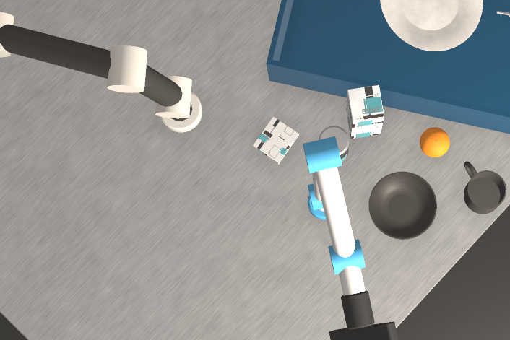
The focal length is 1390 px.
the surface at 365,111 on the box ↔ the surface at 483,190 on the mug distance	0.36 m
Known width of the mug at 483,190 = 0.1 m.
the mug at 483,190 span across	0.1 m
